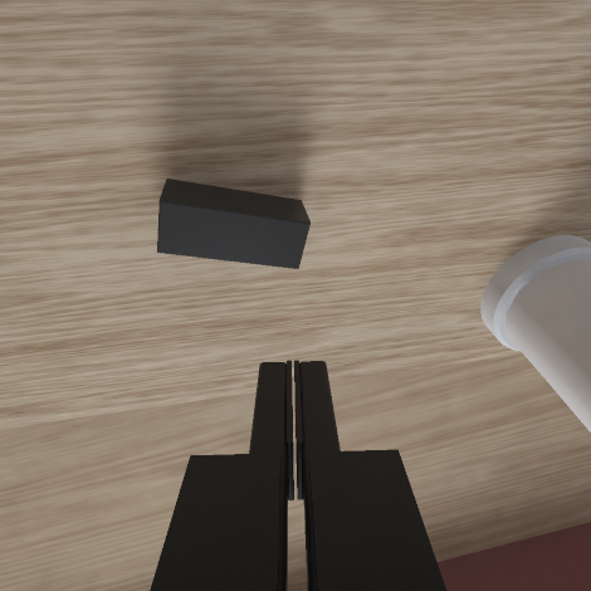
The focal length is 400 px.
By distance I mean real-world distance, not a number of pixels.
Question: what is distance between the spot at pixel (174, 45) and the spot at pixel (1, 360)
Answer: I'd say 220 mm.

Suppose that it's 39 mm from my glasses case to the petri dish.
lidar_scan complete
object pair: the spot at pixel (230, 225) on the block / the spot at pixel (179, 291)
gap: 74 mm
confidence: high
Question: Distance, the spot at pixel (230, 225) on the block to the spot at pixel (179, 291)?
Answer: I get 74 mm.

